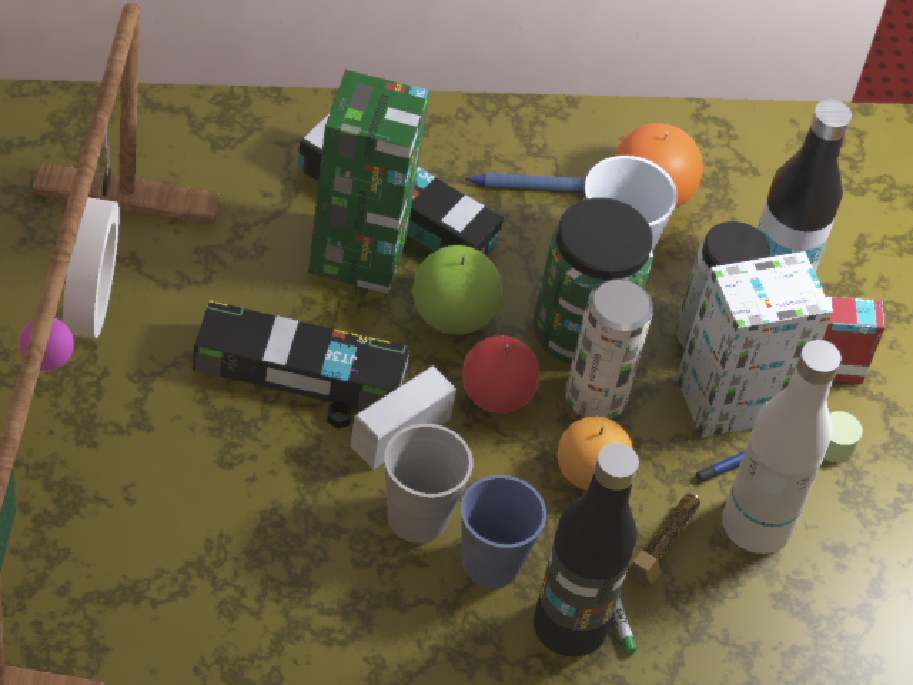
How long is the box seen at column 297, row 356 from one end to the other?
Approx. 0.17 m
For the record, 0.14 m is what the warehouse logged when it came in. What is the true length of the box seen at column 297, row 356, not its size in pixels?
0.14 m
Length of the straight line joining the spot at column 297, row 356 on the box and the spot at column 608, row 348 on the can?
Approx. 0.21 m
